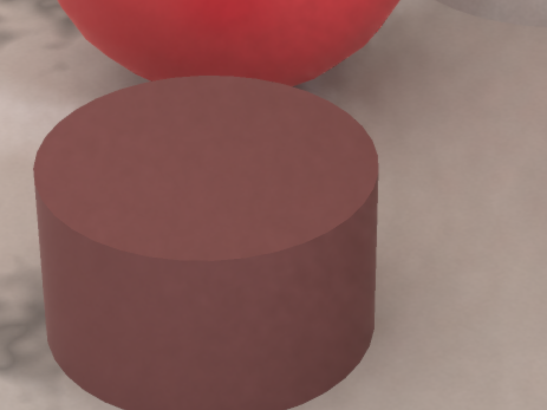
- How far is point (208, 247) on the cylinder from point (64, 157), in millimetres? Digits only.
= 28
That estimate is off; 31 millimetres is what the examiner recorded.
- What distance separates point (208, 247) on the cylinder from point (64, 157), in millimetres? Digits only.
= 31
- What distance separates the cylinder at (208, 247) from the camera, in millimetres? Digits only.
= 290
